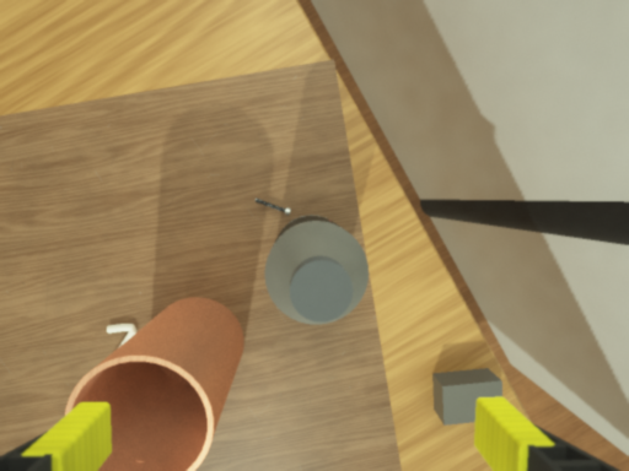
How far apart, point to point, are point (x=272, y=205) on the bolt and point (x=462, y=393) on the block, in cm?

21.7 cm

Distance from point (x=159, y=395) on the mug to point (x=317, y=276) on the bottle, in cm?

18.7 cm

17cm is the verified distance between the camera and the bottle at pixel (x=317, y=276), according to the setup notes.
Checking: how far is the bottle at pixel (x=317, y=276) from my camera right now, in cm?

17 cm

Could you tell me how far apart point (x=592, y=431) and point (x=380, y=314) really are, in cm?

115.4 cm

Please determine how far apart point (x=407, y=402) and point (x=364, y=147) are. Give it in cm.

22.4 cm

